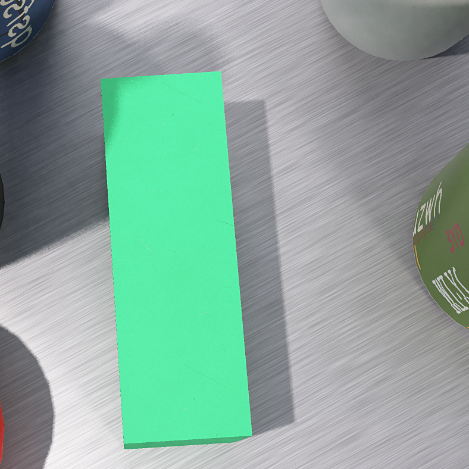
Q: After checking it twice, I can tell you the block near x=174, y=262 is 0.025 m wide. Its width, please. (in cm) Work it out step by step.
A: Physical span = 2.5 cm (from the question)
So the width is 2.5 cm.
